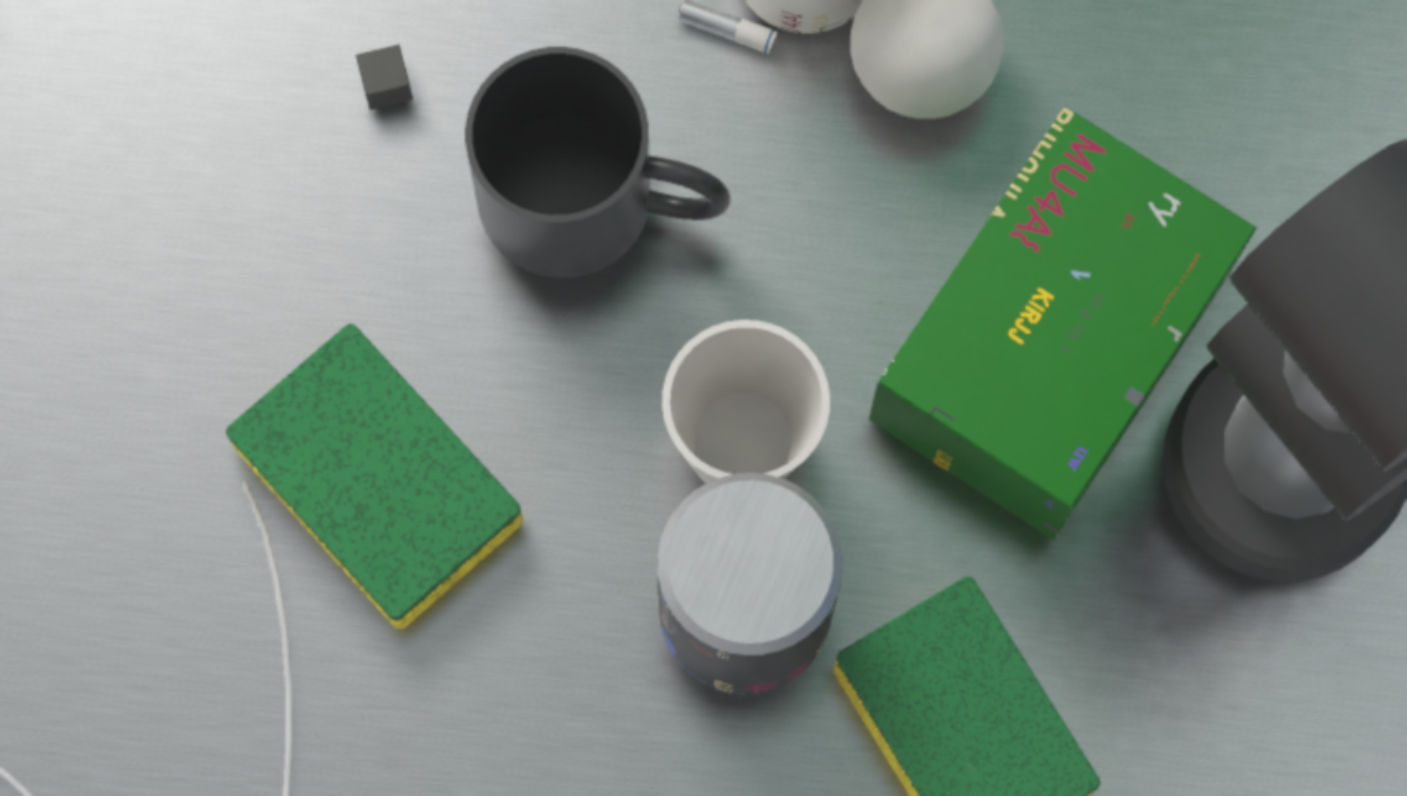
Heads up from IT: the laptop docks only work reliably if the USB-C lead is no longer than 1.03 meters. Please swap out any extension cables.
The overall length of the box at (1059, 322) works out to 0.16 meters.
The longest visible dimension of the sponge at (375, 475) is 0.11 meters.
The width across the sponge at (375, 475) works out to 0.07 meters.
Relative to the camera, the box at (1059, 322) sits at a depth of 1.43 meters.
